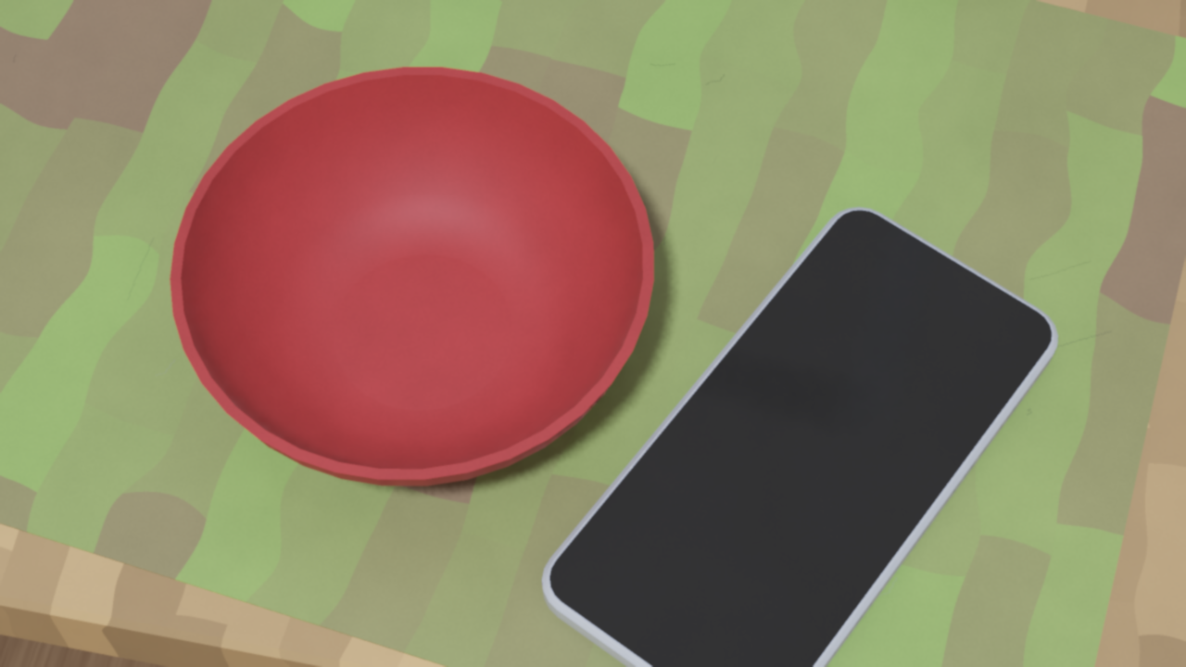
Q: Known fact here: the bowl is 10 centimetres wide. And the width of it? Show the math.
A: Actual size: about 10.0 cm (as stated)
There's nothing to calculate: the width is 10.0 cm.
